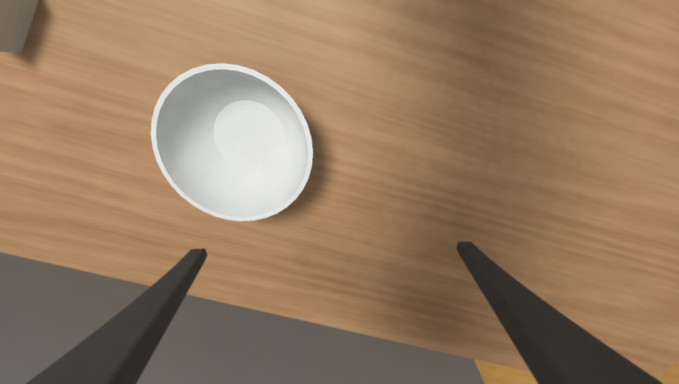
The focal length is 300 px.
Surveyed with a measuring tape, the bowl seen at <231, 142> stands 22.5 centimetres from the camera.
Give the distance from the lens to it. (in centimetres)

22.5 centimetres

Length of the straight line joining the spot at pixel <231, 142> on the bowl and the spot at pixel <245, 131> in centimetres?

1.4 centimetres

